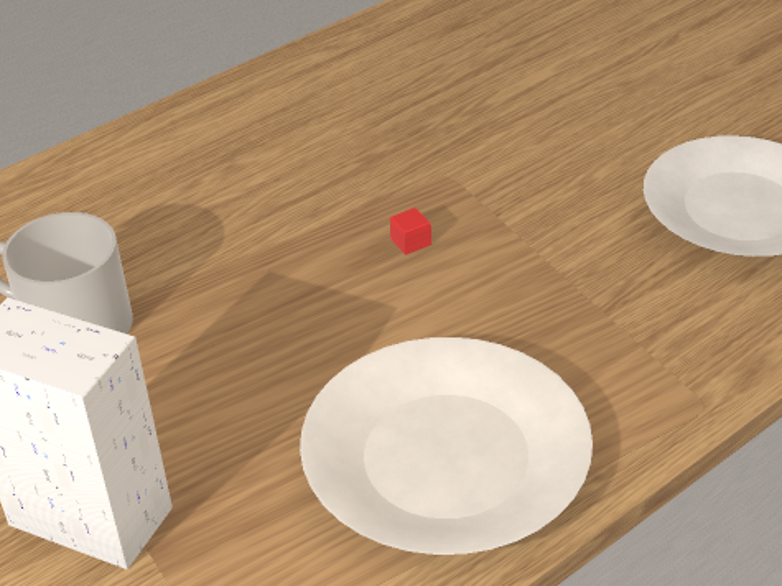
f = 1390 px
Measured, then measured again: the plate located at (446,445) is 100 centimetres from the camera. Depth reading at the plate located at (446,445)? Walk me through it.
Distance = 100.0 cm, as given
No estimate is needed, so the answer is 100.0 cm.
